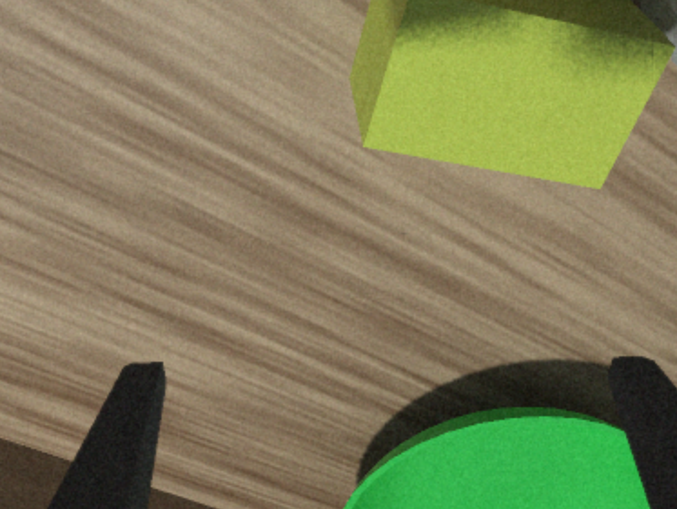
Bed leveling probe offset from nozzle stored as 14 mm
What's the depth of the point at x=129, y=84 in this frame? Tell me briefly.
I'd say 216 mm.

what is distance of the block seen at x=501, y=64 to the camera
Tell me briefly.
It's 181 mm away.

